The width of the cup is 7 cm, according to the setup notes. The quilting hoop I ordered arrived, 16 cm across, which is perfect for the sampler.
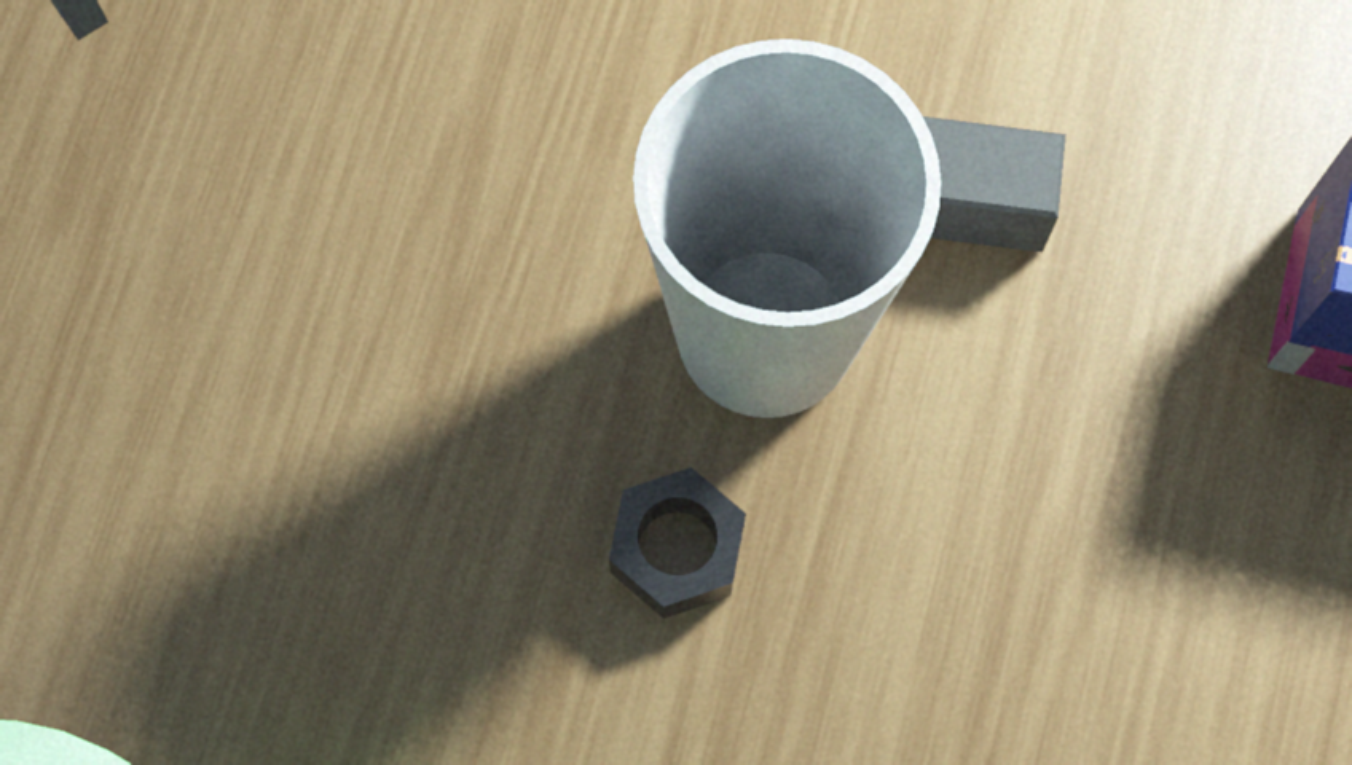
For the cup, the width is 7 cm.
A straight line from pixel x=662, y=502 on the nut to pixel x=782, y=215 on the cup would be 8 cm long.
